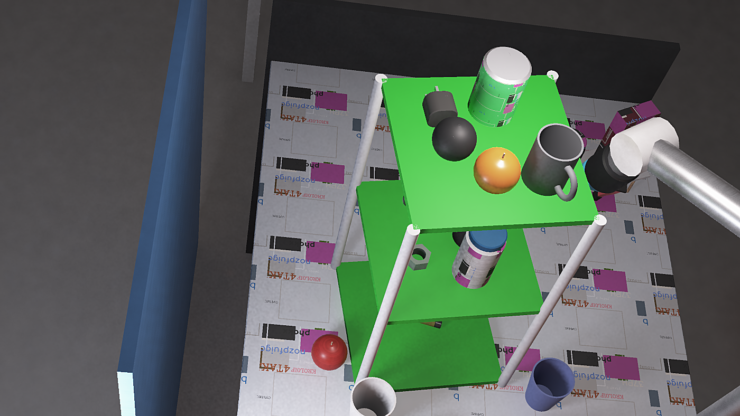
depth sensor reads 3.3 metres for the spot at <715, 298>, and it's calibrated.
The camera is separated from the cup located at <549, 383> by 2.1 metres.
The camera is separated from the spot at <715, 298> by 3.3 metres.
